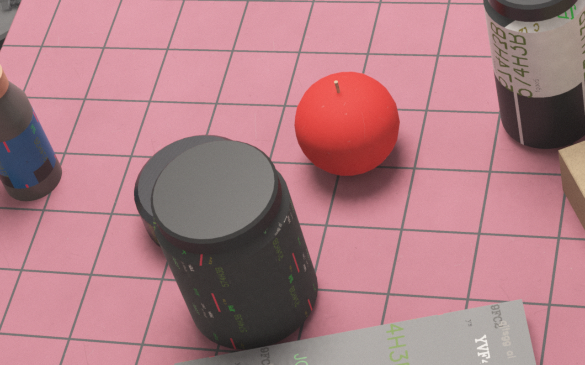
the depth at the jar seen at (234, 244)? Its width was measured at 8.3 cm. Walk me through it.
Actual span: about 8.3 cm (as stated)
Edge pixels: (169, 266), (299, 223)
Span in the image = sqrt((299 - 169)^2 + (266 - 223)^2) = 137 px
Focal length: about 1630 px
Distance from the camera = focal length * actual span / span in the image = 1630 * 8.3 / 137 = 98.8 cm
